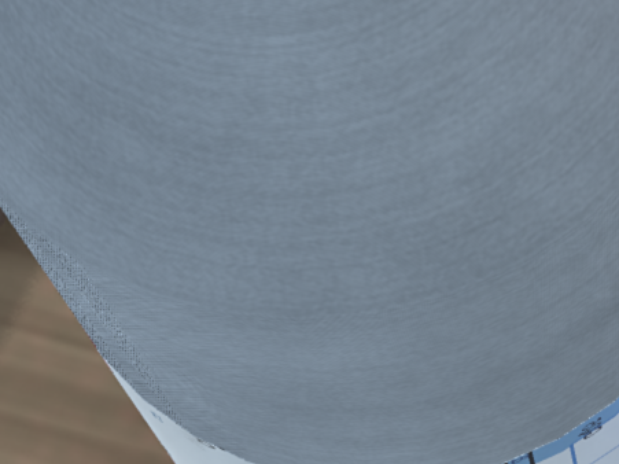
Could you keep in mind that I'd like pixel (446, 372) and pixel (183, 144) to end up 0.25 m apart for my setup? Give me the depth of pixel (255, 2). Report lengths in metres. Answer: 0.322 m
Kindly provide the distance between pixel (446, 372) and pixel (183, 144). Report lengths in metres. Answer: 0.055 m
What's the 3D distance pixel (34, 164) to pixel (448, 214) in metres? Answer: 0.041 m
